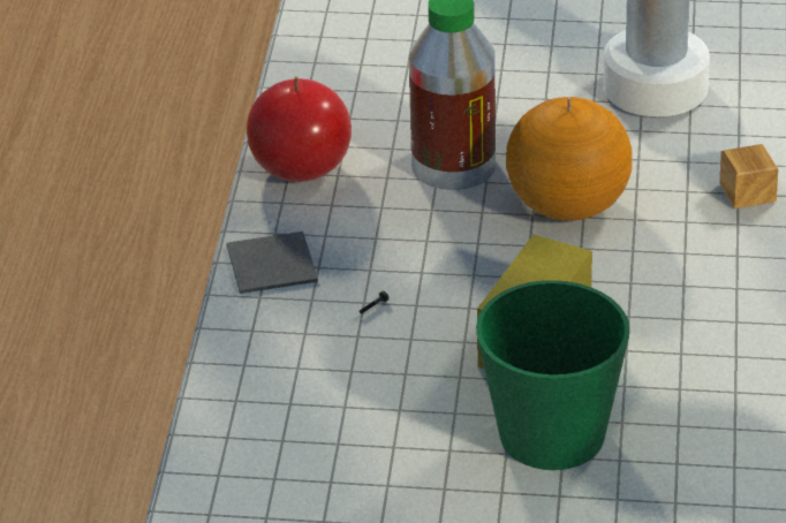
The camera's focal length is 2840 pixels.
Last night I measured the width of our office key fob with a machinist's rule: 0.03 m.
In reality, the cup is 0.08 m wide.
